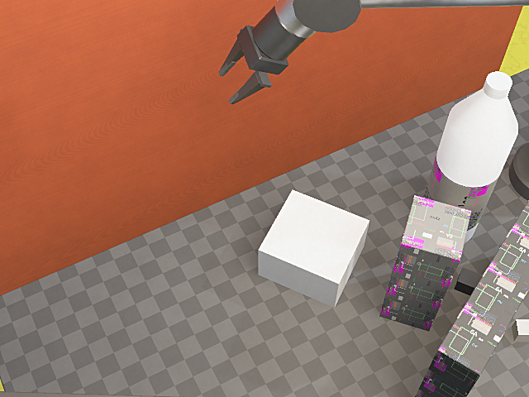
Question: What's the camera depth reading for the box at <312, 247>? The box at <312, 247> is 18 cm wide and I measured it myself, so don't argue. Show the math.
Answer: Actual size ≈ 18.0 cm (from the question)
Endpoints: (270, 228), (354, 265)
Apparent size = √((354 − 270)² + (265 − 228)²) = 92 px
Focal length ≈ 770 px
Depth = focal length × actual size ÷ apparent size = 770 × 18.0 ÷ 92 = 150.7 cm
